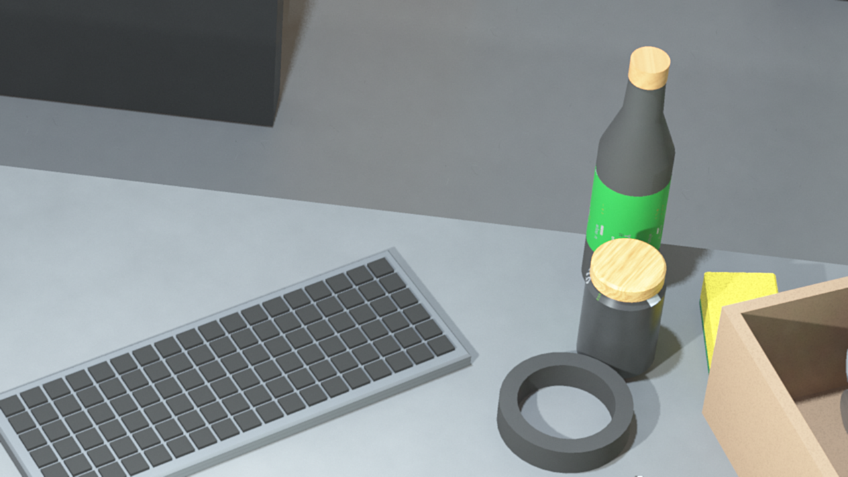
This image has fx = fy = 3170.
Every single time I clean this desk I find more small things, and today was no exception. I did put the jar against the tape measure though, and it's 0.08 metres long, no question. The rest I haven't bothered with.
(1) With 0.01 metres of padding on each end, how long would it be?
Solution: That would be 0.1 metres.
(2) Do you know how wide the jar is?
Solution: 0.05 metres wide.
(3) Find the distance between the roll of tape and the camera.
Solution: It's 1.86 metres away.
